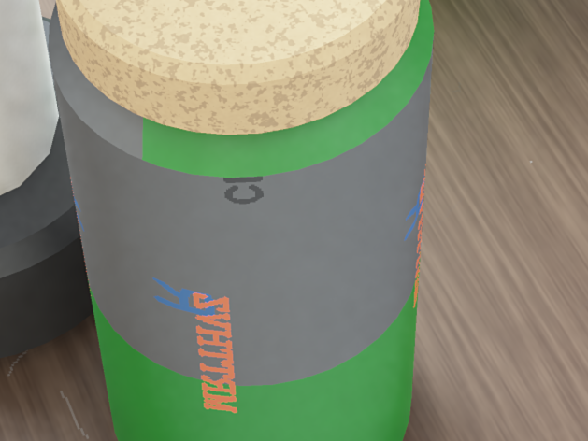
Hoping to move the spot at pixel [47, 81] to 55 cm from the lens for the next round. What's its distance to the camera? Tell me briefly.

38.1 cm from the camera.

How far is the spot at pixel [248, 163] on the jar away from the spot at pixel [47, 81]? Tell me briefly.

That's roughly 10.9 cm.

